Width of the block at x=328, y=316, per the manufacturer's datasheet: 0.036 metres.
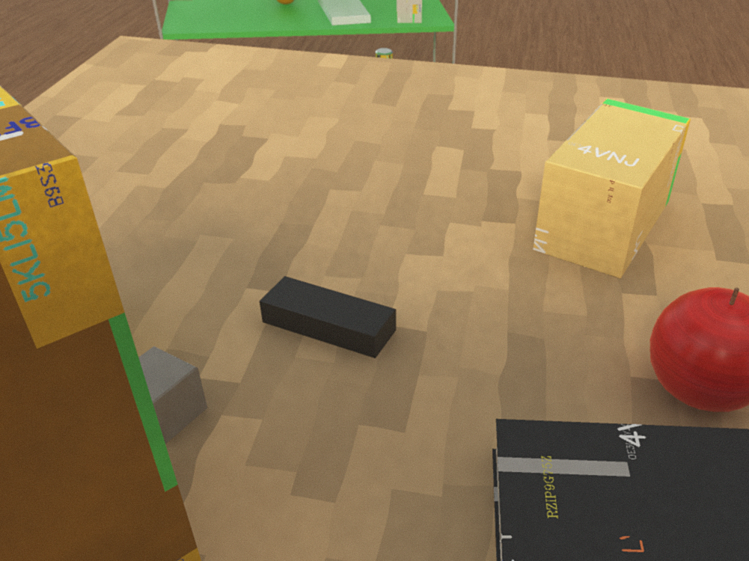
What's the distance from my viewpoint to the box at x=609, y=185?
about 0.531 metres
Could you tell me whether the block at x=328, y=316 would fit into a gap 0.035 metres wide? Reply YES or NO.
NO
